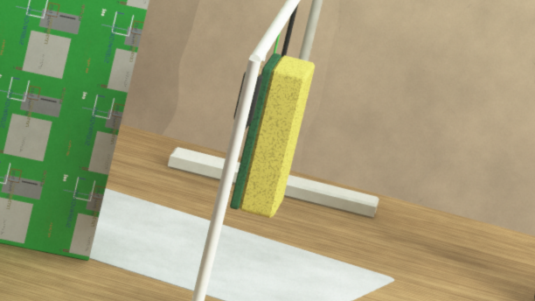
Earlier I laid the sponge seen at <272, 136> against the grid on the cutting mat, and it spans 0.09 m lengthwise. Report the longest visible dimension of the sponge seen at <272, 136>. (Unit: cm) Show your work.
Real size: about 9.0 cm (as stated)
Answer: 9.0 cm
